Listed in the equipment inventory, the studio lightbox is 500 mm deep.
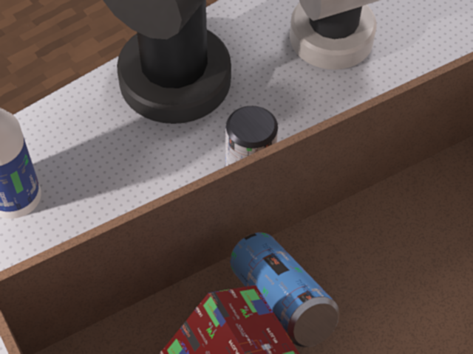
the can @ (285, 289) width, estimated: 46 mm.
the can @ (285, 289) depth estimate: 826 mm.
